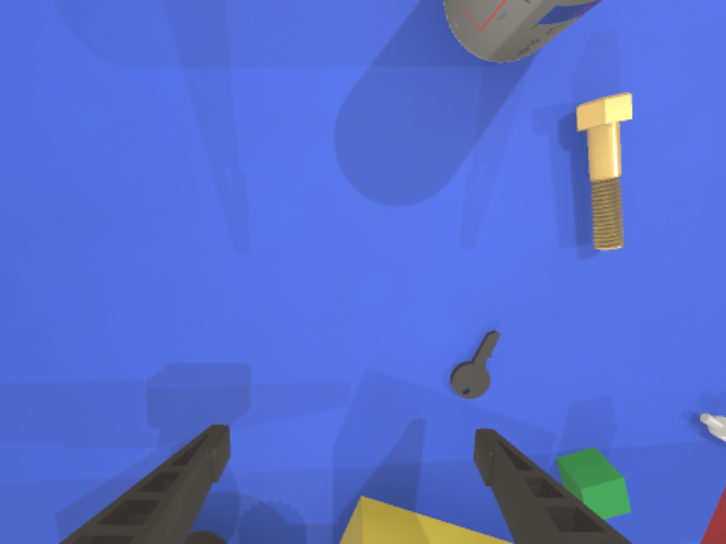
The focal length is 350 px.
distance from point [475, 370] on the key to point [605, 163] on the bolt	11 centimeters
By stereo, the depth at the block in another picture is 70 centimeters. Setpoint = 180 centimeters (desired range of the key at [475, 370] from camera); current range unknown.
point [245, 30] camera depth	15 centimeters
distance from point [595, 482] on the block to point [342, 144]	21 centimeters
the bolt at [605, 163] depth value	16 centimeters
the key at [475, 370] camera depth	18 centimeters
